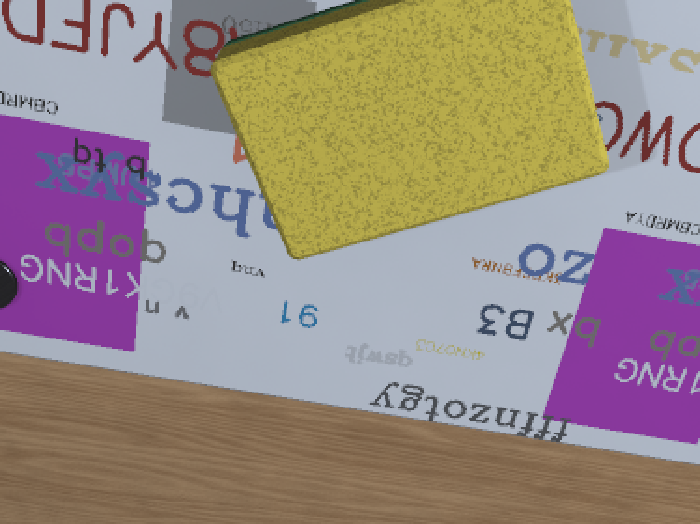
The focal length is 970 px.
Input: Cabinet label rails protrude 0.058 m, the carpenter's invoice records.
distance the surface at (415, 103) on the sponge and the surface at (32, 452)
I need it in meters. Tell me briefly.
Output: roughly 1.16 m
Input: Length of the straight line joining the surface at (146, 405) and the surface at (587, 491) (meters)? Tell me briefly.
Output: 0.598 m or so.
